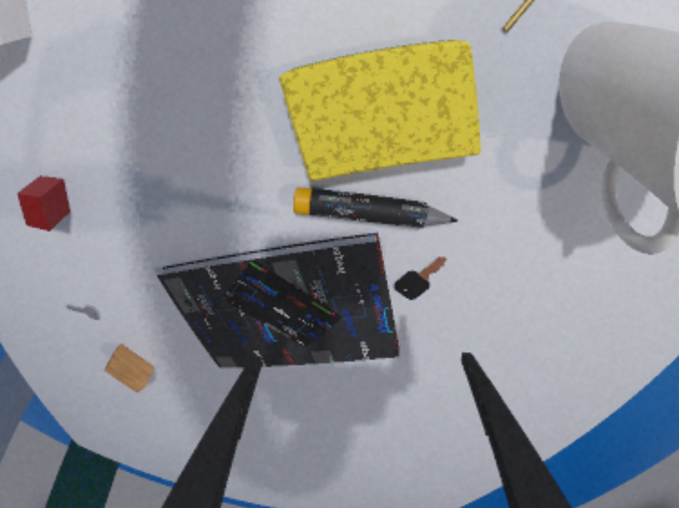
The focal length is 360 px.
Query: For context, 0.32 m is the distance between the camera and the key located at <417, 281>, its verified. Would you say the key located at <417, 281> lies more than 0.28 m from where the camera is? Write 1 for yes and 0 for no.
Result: 1
